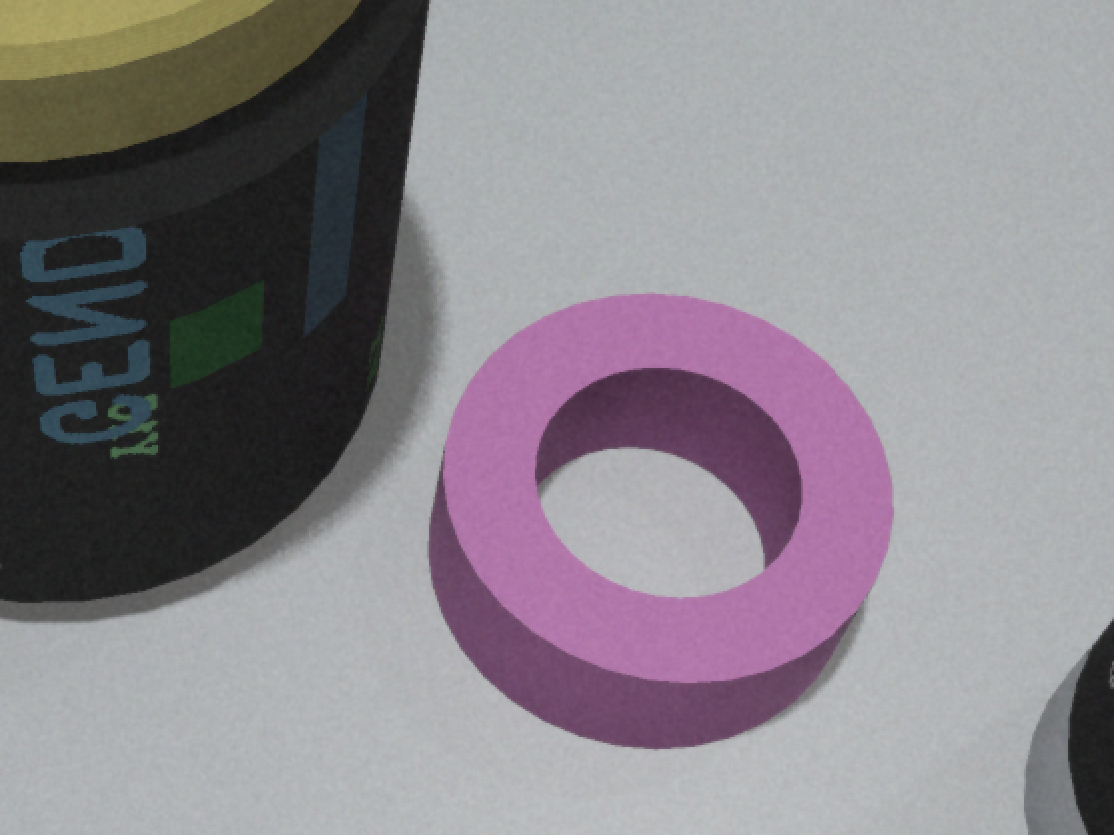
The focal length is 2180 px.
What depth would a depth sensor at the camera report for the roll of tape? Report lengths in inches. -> 10.8 inches
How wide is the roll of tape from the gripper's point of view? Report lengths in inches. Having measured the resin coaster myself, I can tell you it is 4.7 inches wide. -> 2.1 inches
